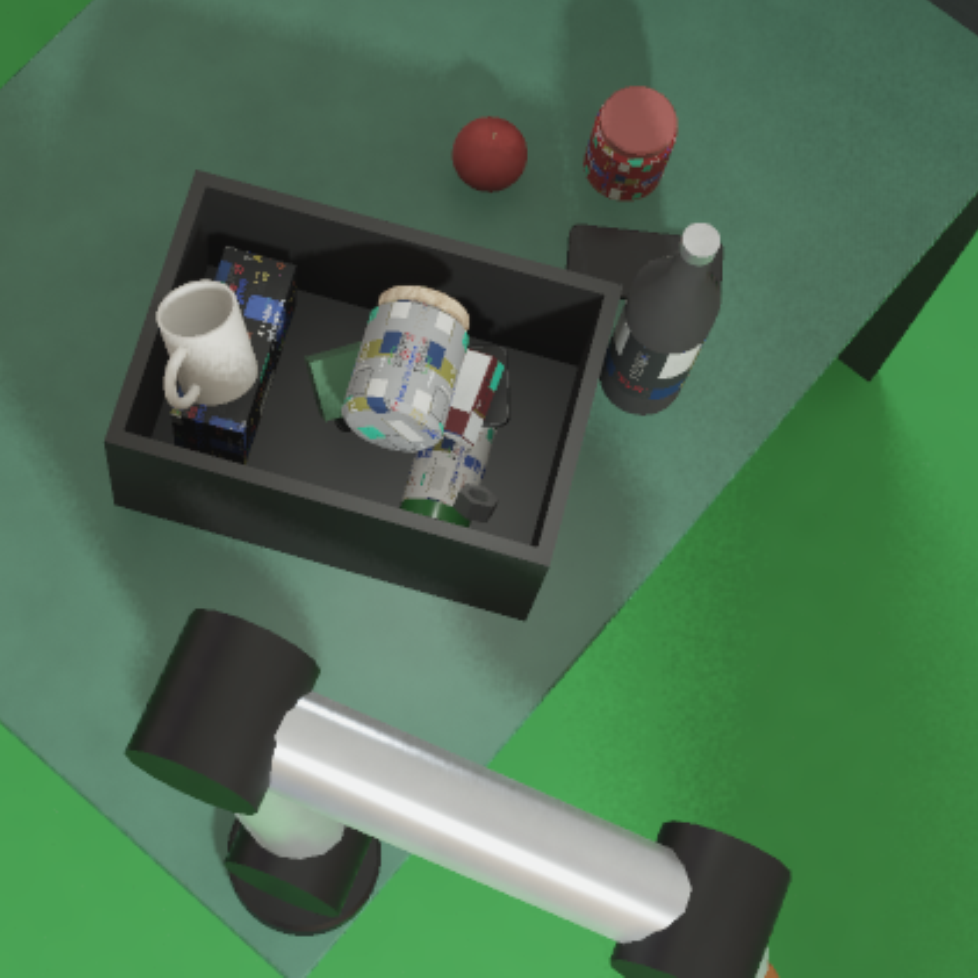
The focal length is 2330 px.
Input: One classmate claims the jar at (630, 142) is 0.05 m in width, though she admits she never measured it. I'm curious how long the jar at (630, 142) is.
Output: The true length of the jar at (630, 142), not its pixel size, is 0.11 m.
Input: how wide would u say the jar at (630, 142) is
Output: The width across the jar at (630, 142) works out to 0.07 m.
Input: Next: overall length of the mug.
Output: The span of the mug along its longest direction is 0.1 m.
